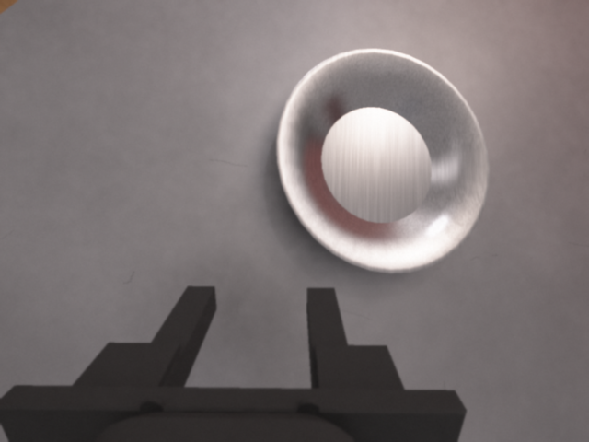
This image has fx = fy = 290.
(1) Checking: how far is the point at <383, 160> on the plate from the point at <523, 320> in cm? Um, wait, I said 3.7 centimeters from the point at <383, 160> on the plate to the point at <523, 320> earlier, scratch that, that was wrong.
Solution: 15.4 cm
